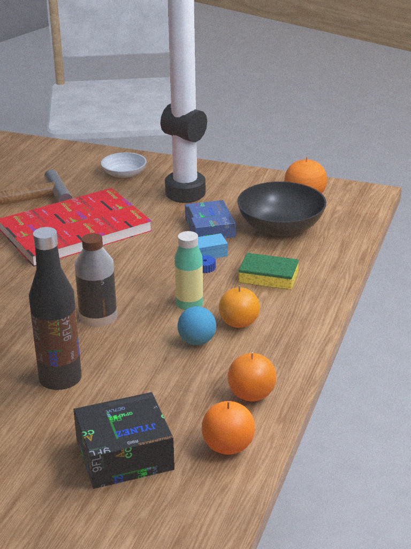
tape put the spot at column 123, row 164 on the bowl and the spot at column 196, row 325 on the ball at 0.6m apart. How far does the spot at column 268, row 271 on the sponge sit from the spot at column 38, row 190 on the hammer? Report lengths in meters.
0.48m
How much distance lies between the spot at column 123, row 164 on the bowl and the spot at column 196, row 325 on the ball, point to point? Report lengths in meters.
0.6m
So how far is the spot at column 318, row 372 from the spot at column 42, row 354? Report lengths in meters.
0.36m
